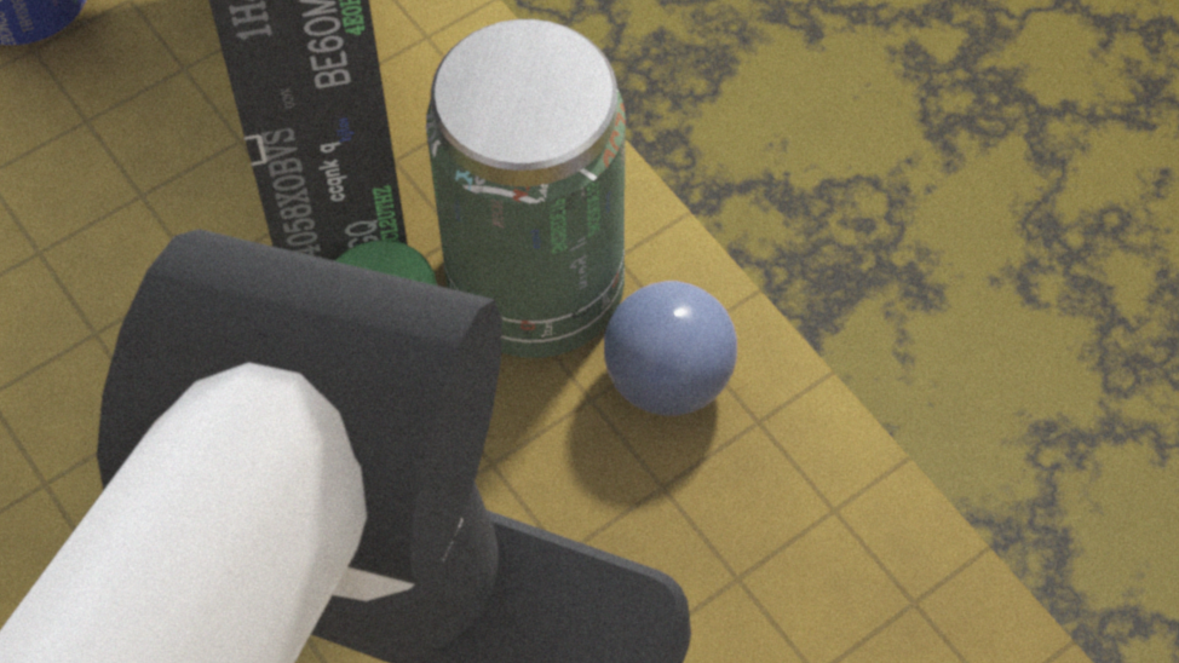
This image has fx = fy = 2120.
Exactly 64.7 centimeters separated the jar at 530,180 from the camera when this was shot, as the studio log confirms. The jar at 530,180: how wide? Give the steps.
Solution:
Distance from the camera = 64.7 cm (your figure)
Edges: (433, 188), (623, 188)
Apparent size = 623 − 433 = 190 px
Physical size = distance from the camera × apparent size ÷ focal length = 64.7 × 190 ÷ 2120 = 5.8 cm
